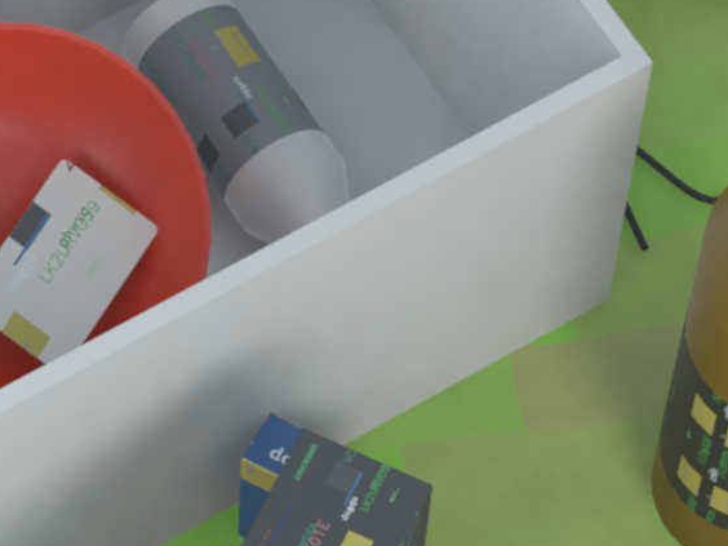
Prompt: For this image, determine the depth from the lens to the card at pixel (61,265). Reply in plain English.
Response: That's 2.14 m.

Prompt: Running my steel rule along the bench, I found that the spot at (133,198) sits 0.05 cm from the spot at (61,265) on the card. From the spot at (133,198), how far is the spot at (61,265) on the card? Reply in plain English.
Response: I think there's been a mix-up: it looks like 0.05 m, not 0.05 cm.

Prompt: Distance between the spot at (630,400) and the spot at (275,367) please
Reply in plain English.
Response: That's roughly 0.21 m.

